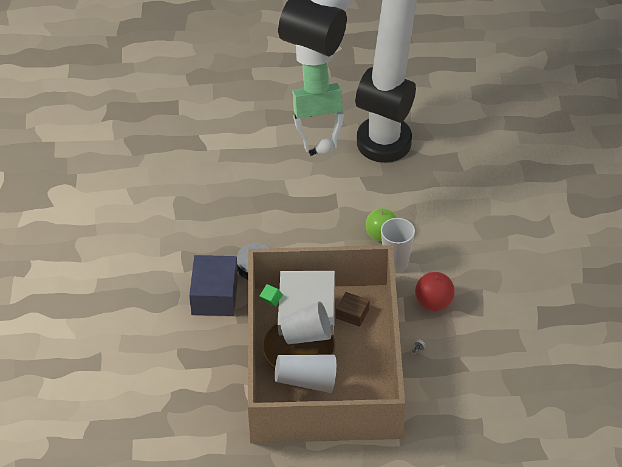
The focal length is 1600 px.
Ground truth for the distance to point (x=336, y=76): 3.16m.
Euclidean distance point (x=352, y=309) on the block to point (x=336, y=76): 0.61m
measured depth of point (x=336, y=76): 3.16m
